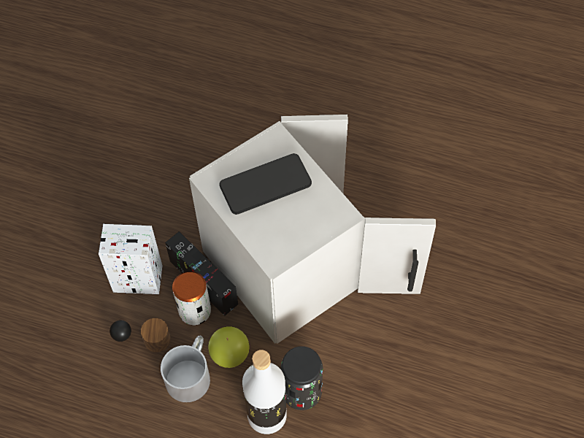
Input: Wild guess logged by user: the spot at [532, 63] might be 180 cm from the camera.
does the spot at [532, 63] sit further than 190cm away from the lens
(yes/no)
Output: Yes.
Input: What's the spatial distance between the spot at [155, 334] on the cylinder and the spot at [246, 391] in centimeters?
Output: 29cm.
